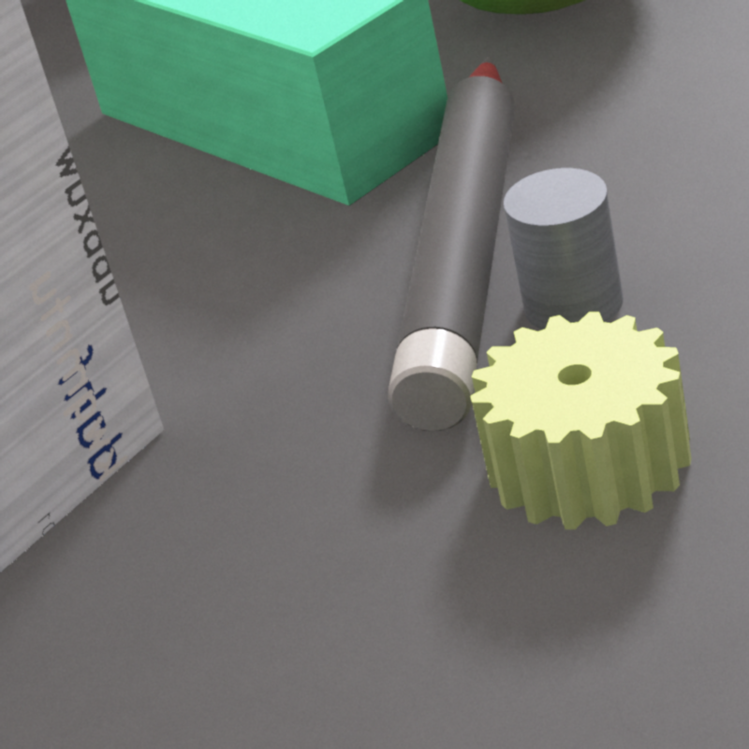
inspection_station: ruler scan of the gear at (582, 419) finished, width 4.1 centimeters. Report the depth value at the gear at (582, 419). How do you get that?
True size = 4.1 cm (your figure)
Endpoints: (480, 434), (685, 406)
Size in pixels = sqrt((685 - 480)^2 + (434 - 406)^2) = 207 px
Focal length: about 2050 px
Distance from the camera = focal length * true size / size in pixels = 2050 * 4.1 / 207 = 40.6 cm
